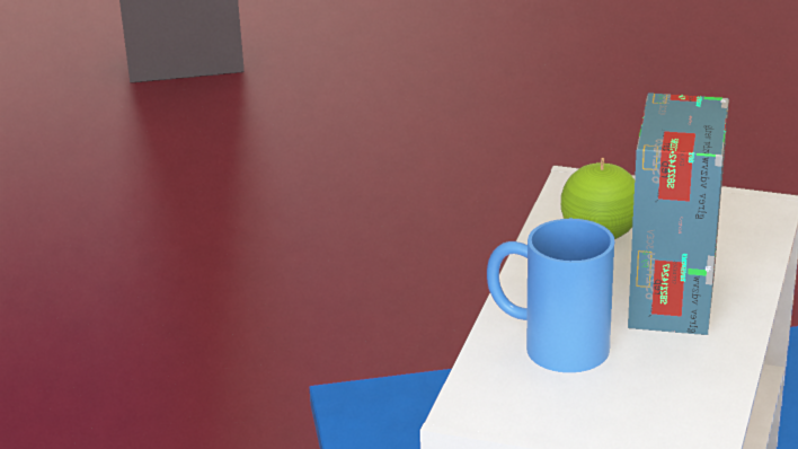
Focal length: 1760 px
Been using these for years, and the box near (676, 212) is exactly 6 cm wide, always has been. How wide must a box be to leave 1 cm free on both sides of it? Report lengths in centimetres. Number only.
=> 8
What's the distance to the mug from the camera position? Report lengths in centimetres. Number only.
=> 124
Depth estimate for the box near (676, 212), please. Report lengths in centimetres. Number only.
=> 126
